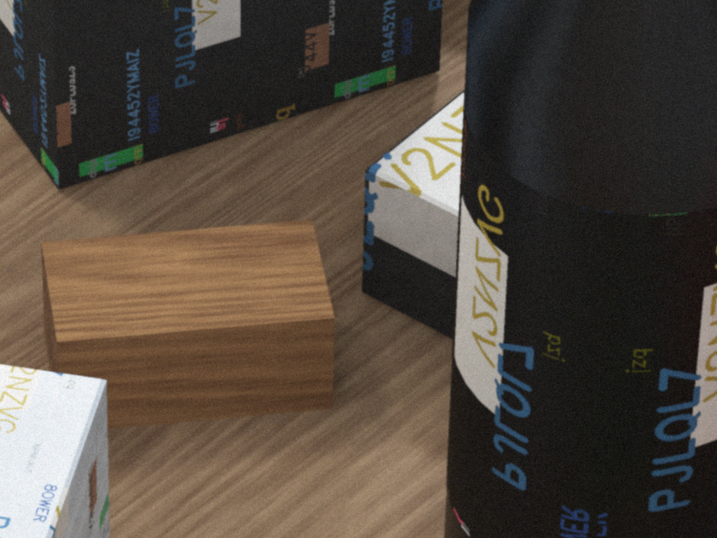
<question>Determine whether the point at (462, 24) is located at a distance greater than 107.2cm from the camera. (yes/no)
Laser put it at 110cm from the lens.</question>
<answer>yes</answer>
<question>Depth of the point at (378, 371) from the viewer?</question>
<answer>100.6cm</answer>
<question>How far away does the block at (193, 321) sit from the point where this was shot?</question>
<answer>97.7cm</answer>
